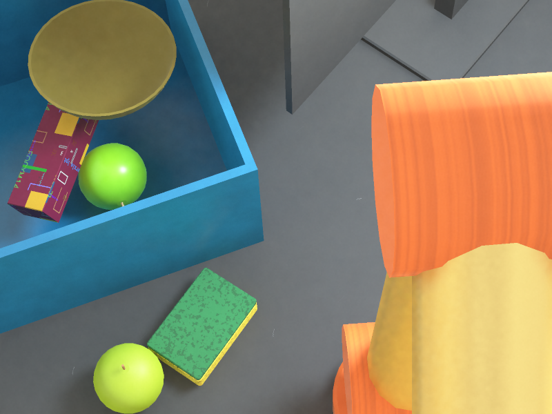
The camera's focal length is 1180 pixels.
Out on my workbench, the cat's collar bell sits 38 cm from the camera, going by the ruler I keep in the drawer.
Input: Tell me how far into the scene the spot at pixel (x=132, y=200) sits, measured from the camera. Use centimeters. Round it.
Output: 127 cm
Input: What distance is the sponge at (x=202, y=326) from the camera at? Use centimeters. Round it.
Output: 121 cm
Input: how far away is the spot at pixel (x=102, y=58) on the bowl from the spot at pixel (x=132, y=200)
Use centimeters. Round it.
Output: 15 cm
